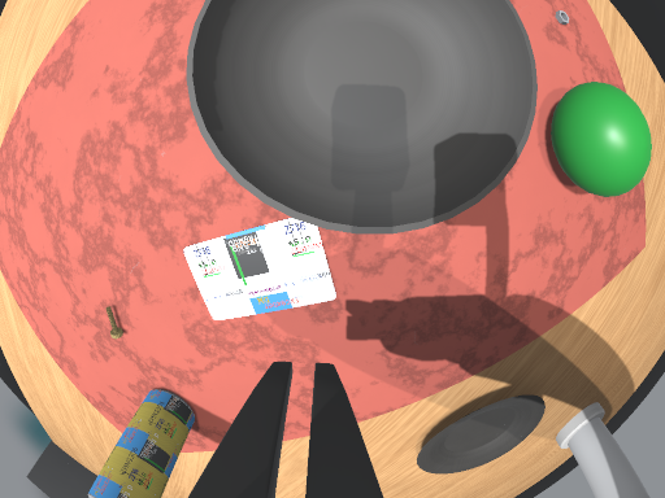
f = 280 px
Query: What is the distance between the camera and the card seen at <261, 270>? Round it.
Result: 0.16 meters
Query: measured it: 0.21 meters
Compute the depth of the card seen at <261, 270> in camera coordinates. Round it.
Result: 0.21 meters
